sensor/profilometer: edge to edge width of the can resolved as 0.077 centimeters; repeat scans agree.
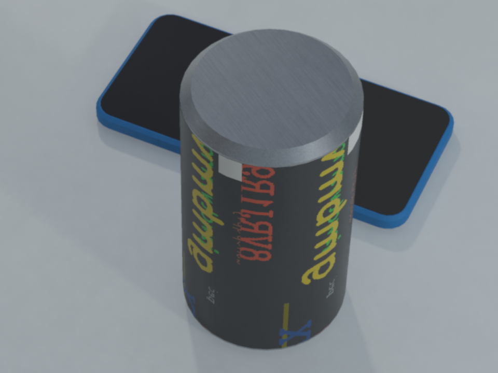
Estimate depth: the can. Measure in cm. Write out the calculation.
0.077 centimeters can't be right, so I'll go by the picture.
True size ≈ 6.5 cm
Edges: (181, 189), (355, 189)
Size in the image = 355 - 181 = 174 px
Focal length ≈ 1860 px
Distance = focal length × true size / size in the image = 1860 × 6.5 / 174 = 69.5 cm
